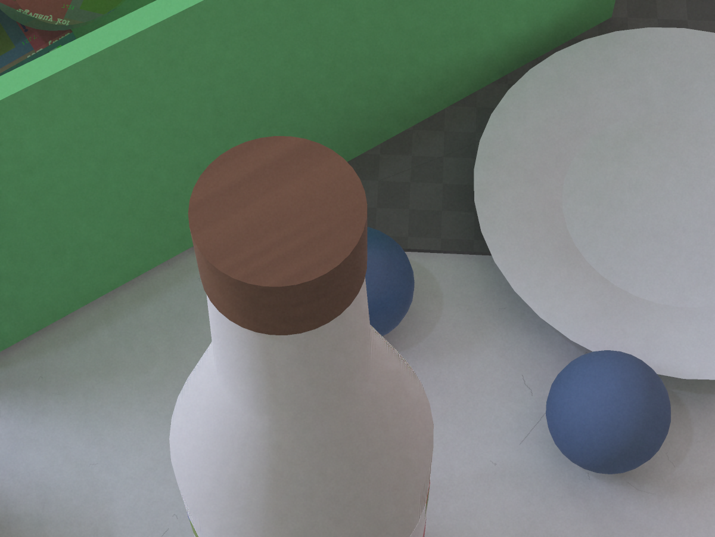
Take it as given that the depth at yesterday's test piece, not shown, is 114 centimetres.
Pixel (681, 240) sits 48.6 centimetres from the camera.
